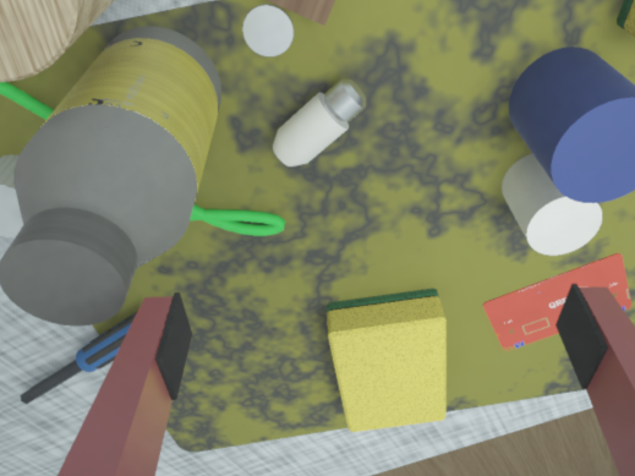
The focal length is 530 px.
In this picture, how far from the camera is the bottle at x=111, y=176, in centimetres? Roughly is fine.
Depth: 15 centimeters.
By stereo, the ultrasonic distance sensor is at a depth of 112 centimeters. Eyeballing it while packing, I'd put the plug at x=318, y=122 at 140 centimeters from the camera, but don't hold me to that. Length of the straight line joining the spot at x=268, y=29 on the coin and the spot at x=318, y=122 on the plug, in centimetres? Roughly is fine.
I'd say 4 centimeters.
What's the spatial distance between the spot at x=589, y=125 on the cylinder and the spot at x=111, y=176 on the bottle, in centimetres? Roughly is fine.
16 centimeters or so.
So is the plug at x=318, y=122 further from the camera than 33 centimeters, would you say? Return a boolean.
False
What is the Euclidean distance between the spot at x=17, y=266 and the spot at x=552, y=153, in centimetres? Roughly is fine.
The distance is about 18 centimeters.
